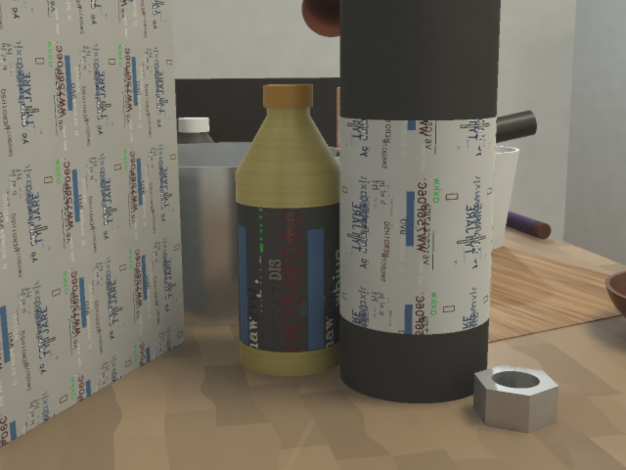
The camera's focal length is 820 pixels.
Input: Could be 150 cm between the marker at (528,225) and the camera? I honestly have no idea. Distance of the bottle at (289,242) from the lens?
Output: roughly 48 cm
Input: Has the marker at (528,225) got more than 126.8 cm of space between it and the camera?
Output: nope
